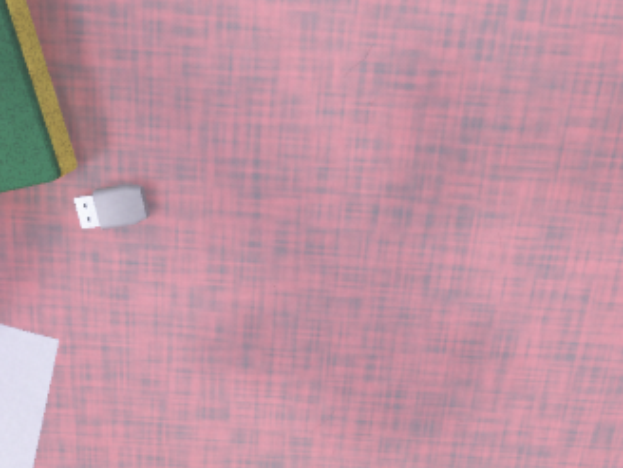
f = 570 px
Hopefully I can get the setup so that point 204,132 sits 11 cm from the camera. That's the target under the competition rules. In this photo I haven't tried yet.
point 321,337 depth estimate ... 27.5 cm
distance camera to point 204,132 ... 24.3 cm
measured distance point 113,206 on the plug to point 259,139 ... 7 cm
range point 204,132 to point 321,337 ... 11.1 cm
